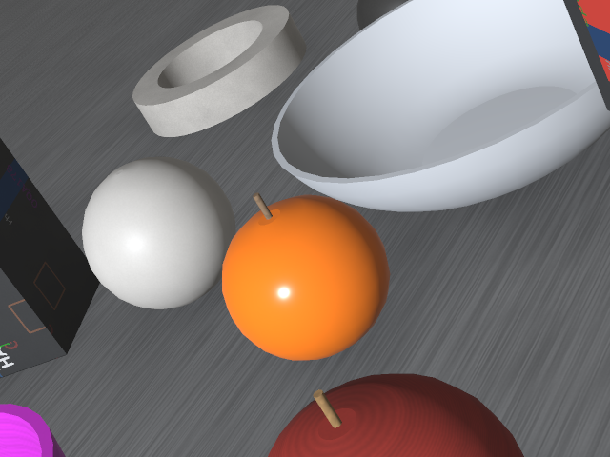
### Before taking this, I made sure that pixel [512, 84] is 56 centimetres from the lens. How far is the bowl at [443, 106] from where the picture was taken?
57 centimetres

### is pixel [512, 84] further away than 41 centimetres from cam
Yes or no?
yes

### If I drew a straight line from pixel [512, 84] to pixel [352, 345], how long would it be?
19 centimetres

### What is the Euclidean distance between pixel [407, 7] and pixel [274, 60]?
16 centimetres

